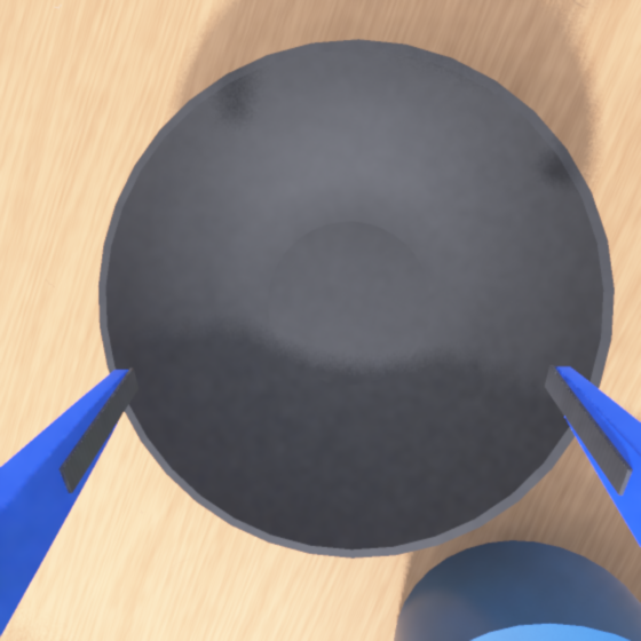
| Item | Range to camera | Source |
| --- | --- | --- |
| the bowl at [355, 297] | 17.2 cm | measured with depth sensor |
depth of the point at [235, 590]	19.3 cm
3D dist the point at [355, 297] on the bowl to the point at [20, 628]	21.9 cm
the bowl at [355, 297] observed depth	17.2 cm
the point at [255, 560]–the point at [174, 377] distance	8.8 cm
